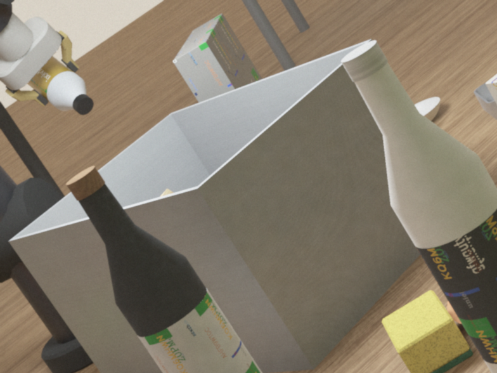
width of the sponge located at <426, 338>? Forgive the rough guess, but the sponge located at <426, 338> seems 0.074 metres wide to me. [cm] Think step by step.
Distance from the camera ≈ 110.5 cm
Opposite edges: (399, 354), (453, 321)
Span in pixels = √((453 - 399)² + (354 - 321)²) = 63 px
Focal length ≈ 1280 px
Actual span = distance from the camera · span in pixels / focal length = 110.5 · 63 / 1280 = 5.4 cm
